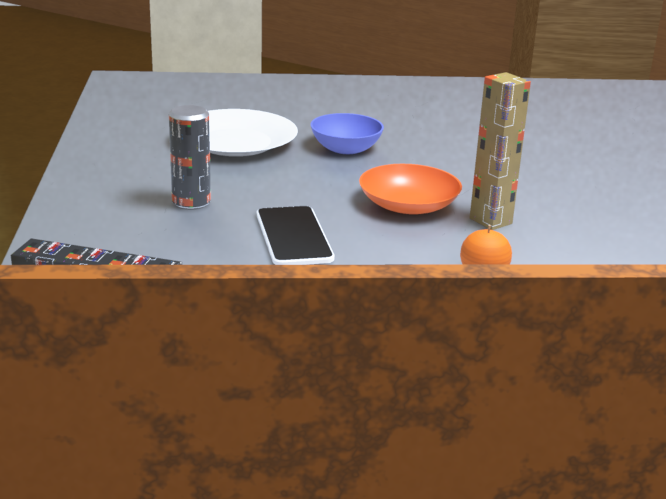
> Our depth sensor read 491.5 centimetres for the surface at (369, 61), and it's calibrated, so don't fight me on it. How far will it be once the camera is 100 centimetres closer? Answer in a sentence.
That comes to 391.5 centimetres.
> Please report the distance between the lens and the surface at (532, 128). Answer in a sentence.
It's 186.8 centimetres away.
